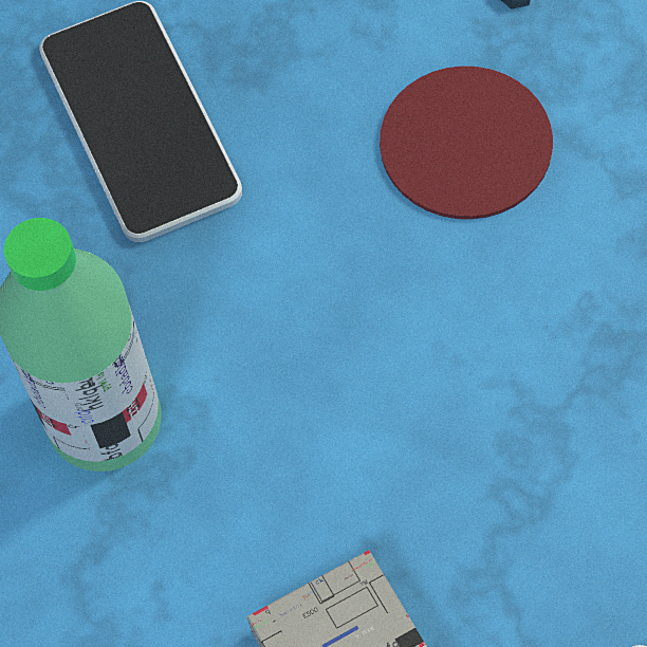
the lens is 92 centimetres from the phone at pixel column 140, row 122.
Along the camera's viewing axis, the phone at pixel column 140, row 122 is 92 centimetres out.
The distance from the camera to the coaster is 91.7 centimetres.
